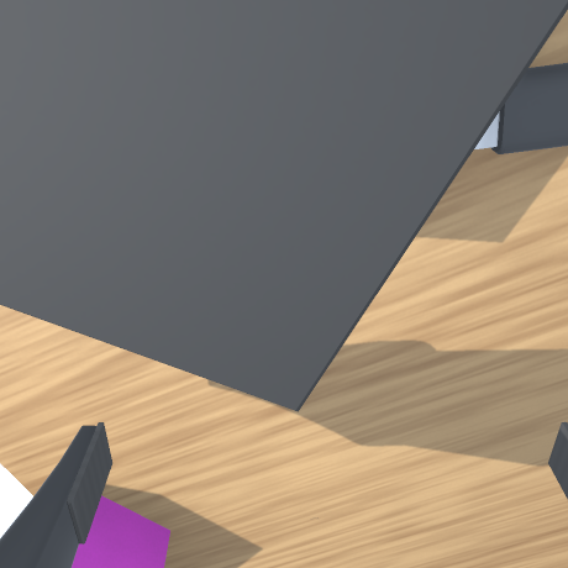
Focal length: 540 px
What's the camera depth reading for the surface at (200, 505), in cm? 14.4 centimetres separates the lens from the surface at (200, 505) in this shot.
14.4 centimetres
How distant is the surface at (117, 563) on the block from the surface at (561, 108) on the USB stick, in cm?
13.5 centimetres
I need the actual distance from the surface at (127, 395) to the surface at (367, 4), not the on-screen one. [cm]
10.5 centimetres
